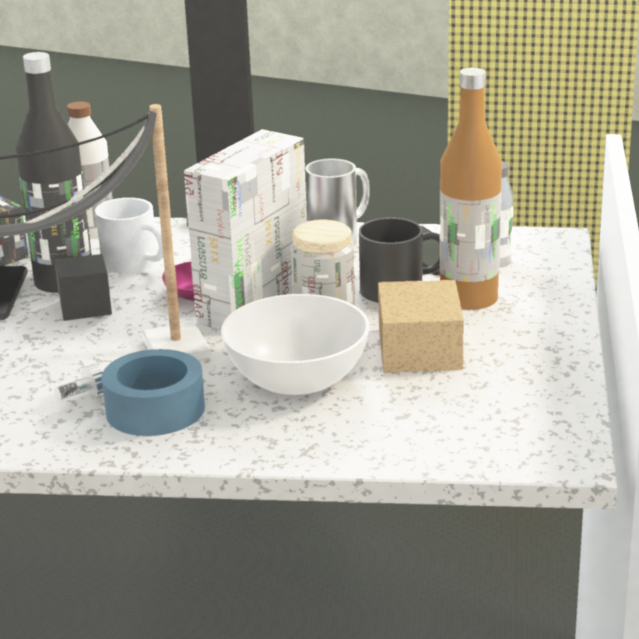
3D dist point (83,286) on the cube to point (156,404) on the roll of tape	0.3 metres
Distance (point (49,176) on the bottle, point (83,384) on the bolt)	0.32 metres
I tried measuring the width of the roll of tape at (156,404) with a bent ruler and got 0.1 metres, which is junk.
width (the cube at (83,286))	0.06 metres
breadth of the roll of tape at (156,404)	0.11 metres
